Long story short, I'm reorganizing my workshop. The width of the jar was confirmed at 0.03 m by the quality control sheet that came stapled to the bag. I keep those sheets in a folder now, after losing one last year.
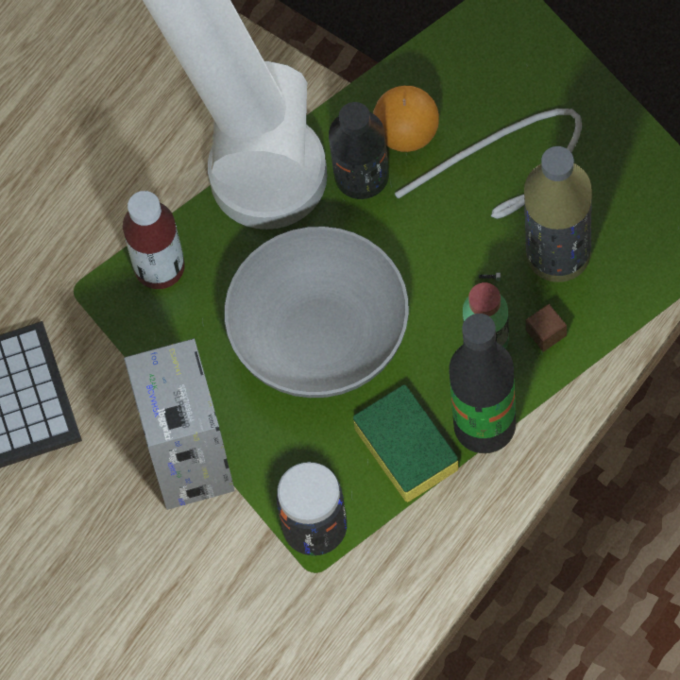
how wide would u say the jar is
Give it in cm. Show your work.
Physical size: about 3.0 cm (given)
Answer: 3.0 cm
